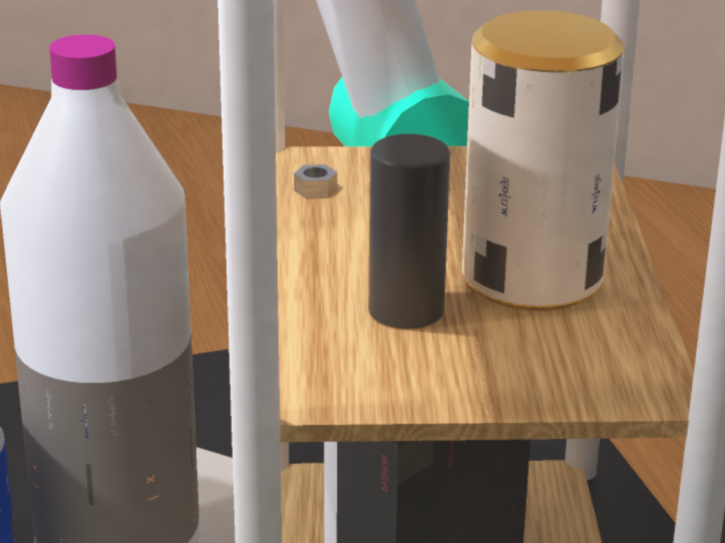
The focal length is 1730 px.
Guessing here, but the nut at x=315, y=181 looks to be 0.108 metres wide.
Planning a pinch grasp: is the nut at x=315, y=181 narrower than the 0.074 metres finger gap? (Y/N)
Y

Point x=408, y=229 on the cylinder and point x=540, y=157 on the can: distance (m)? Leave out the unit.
0.065

